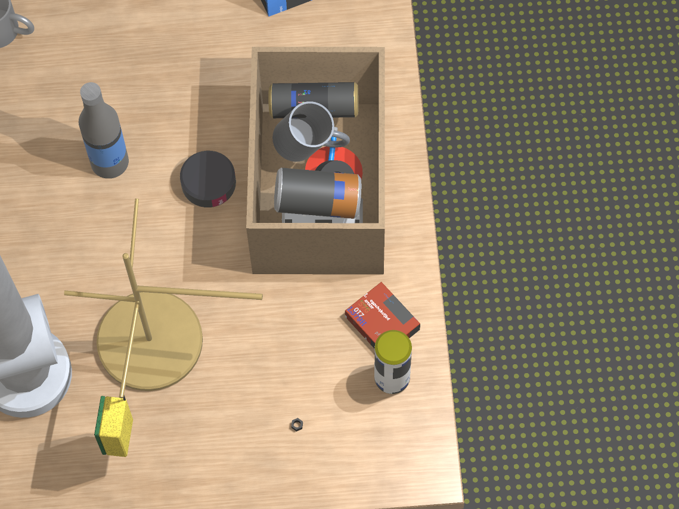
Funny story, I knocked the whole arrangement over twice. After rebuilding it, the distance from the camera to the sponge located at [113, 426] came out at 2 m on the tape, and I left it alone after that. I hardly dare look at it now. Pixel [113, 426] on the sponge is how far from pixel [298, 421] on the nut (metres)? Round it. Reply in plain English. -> Straight line: 0.2 m.
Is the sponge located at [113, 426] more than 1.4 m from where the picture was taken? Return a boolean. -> True
